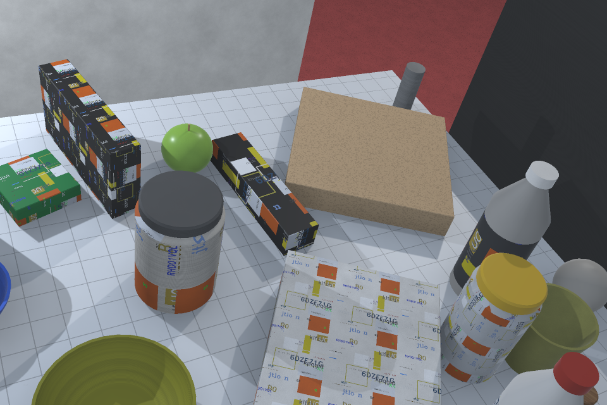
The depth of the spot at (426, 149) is 91.2 cm.
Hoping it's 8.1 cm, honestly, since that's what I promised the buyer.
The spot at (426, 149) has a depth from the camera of 91.2 cm.
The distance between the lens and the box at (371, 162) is 86.9 cm.
